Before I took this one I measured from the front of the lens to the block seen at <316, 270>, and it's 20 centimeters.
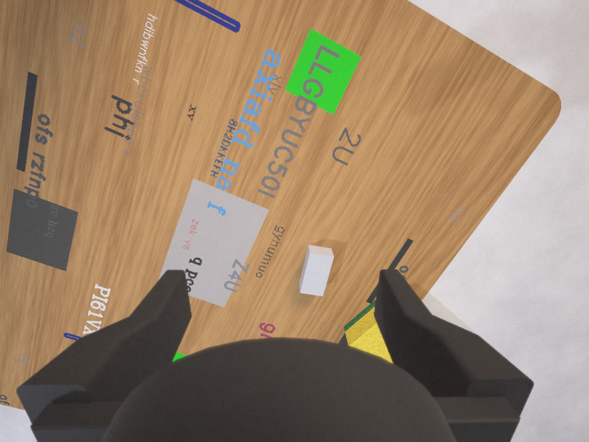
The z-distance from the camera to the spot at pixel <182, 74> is 16.3 centimeters.
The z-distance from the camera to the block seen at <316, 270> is 20 centimeters.
